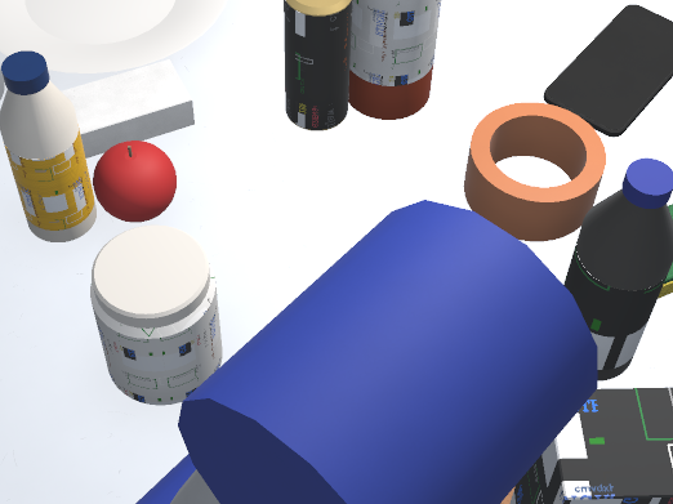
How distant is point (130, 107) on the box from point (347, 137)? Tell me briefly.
About 18 cm, straight-line.
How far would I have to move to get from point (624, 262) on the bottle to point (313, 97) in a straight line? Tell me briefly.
roughly 32 cm
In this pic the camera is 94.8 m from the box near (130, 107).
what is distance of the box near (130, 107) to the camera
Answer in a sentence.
Roughly 94.8 cm. The 94.8 m figure must have the wrong number or unit.
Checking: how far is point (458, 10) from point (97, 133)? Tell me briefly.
About 35.9 cm apart.
